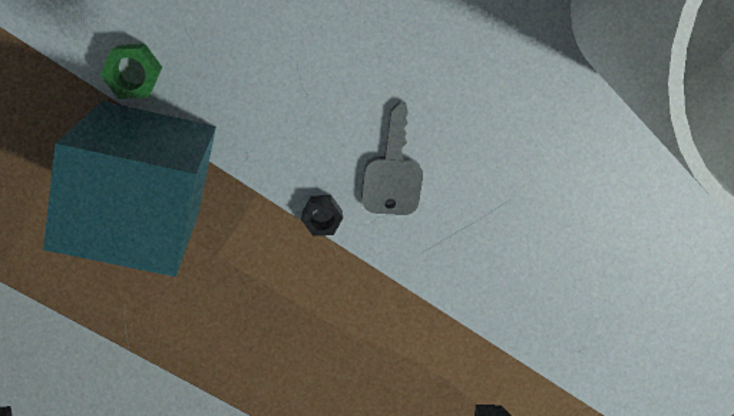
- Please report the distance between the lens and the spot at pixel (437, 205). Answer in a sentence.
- The camera sees the spot at pixel (437, 205) at a depth of 24.5 cm.
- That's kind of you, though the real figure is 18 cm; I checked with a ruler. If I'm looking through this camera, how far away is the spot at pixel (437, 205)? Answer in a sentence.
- Relative to the camera, the spot at pixel (437, 205) sits at a depth of 18 cm.
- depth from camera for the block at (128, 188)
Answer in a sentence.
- The block at (128, 188) sits 13.5 cm from the camera.
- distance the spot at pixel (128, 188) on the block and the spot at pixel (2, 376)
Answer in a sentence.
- From the spot at pixel (128, 188) on the block to the spot at pixel (2, 376) it is 74.7 cm.
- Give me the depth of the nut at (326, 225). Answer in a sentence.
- In camera coordinates, the nut at (326, 225) has a depth of 17.6 cm.
